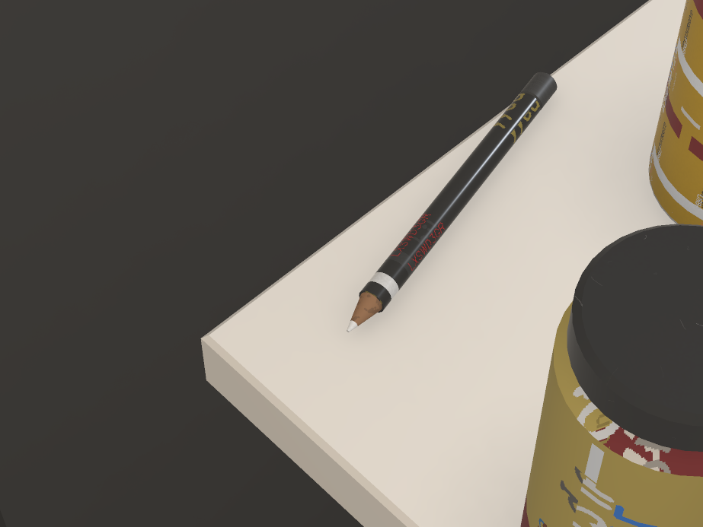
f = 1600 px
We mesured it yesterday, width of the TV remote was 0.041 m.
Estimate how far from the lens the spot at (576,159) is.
Approx. 0.574 m
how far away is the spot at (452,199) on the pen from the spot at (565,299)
Approx. 0.052 m
